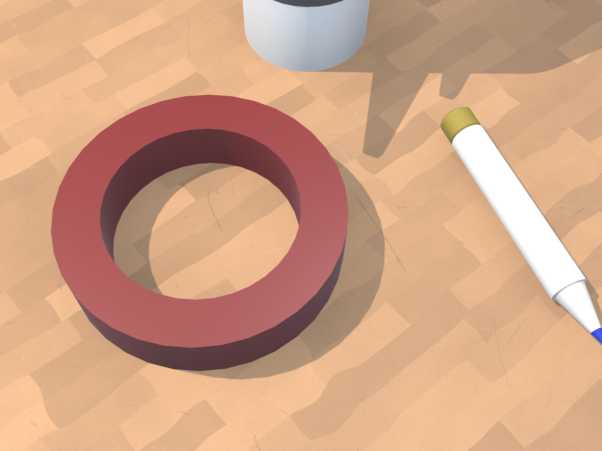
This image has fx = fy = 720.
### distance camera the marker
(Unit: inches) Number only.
11.3

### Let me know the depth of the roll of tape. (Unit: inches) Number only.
11.8

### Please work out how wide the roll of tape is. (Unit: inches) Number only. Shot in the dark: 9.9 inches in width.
4.4

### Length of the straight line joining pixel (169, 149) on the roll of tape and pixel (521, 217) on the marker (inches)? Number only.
5.7

